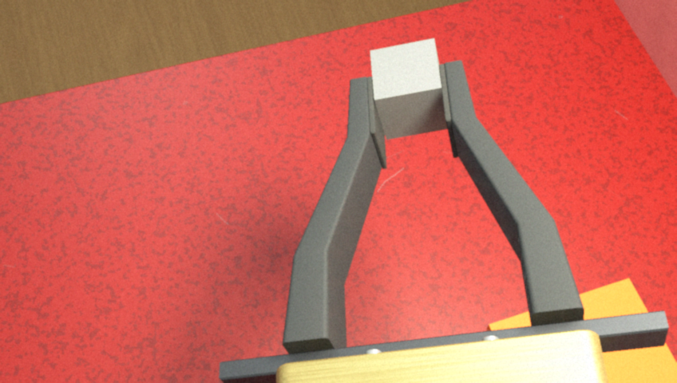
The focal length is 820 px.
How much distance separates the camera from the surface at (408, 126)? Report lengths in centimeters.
30

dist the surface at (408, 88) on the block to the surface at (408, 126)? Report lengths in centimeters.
2

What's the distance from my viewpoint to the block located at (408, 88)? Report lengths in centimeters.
29

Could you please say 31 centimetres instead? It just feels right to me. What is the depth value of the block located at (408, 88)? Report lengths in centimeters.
29

